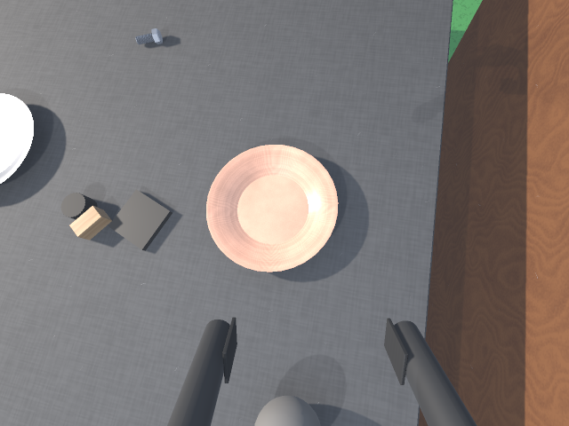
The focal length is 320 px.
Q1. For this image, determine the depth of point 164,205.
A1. about 42.3 cm

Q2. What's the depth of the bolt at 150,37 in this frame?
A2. about 48.6 cm

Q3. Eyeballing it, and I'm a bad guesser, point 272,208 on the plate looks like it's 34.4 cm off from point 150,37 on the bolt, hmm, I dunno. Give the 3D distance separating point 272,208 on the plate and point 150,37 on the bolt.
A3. about 33.5 cm

